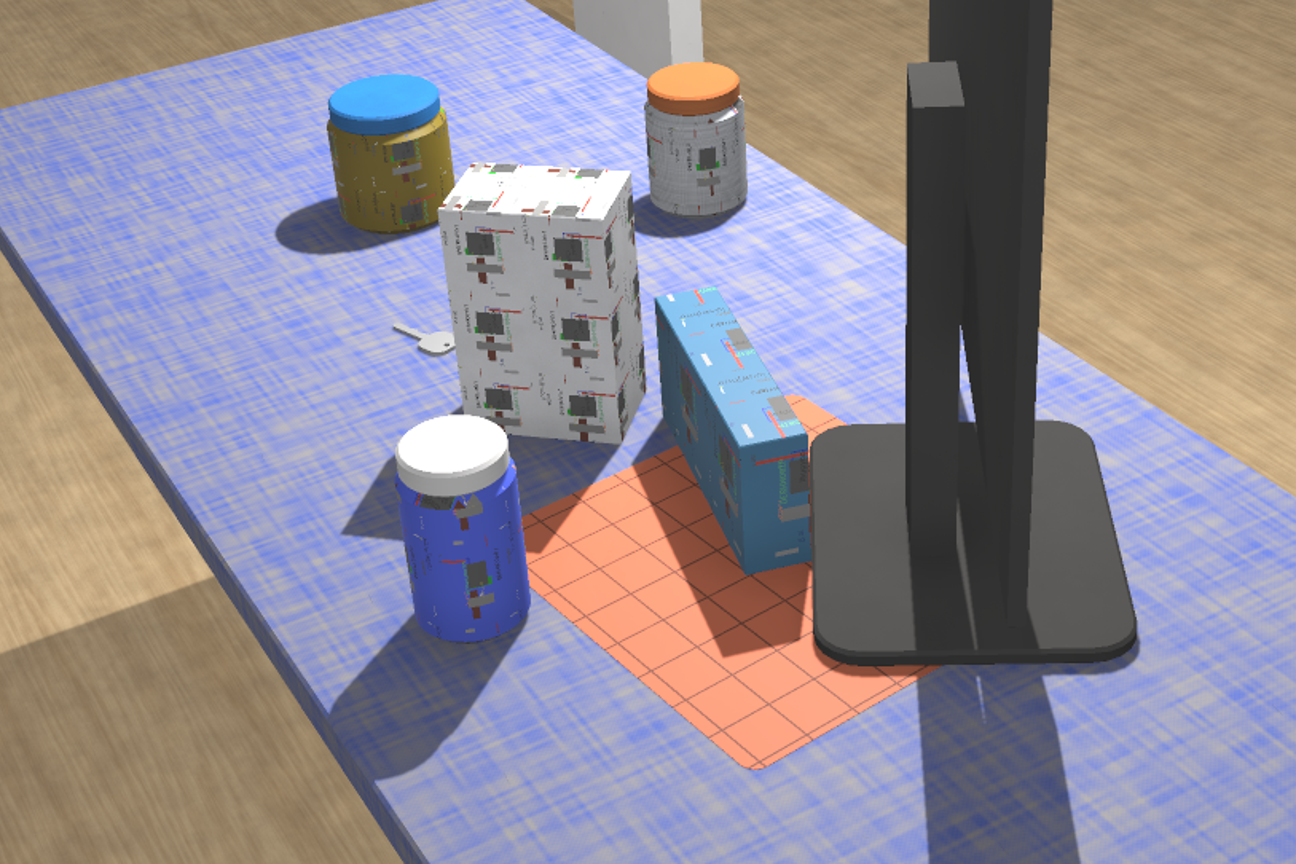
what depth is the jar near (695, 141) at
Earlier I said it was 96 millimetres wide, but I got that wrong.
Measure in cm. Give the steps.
Real size ≈ 7.1 cm
Opposite edges: (647, 142), (744, 137)
Size in pixels = √((744 − 647)² + (142 − 137)²) = 97 px
Focal length ≈ 2010 px
Distance = focal length × real size / size in pixels = 2010 × 7.1 / 97 = 147.1 cm
